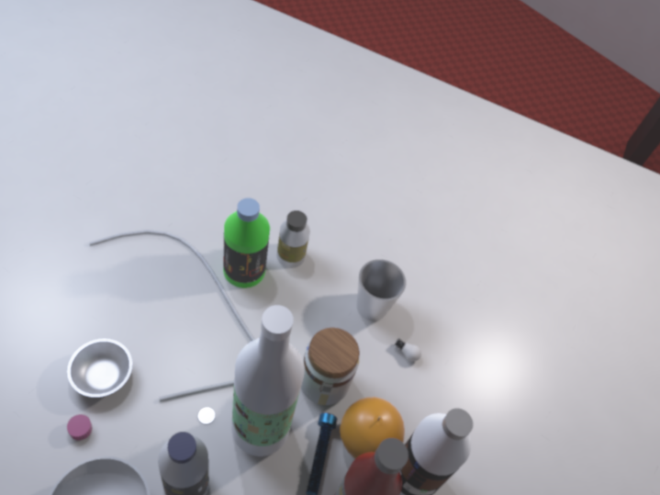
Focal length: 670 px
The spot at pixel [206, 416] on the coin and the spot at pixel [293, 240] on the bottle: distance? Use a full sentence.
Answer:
A string stretched from the spot at pixel [206, 416] on the coin to the spot at pixel [293, 240] on the bottle would measure 27 centimetres.
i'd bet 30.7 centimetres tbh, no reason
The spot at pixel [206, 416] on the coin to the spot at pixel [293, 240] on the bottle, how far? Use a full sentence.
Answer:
The Euclidean distance from the spot at pixel [206, 416] on the coin to the spot at pixel [293, 240] on the bottle measures 27 centimetres.
